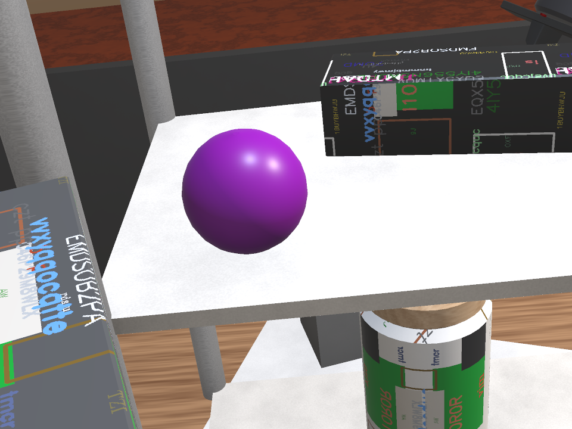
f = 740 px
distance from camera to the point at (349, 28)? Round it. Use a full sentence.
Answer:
Relative to the camera, the point at (349, 28) sits at a depth of 3.62 metres.
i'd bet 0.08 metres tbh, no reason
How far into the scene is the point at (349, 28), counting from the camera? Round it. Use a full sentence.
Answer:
Seen from the camera, the point at (349, 28) lies at a depth of 3.62 metres.
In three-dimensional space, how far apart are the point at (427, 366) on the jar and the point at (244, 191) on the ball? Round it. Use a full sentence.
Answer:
A string stretched from the point at (427, 366) on the jar to the point at (244, 191) on the ball would measure 0.17 metres.
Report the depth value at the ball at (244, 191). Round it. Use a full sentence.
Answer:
In camera coordinates, the ball at (244, 191) has a depth of 0.25 metres.
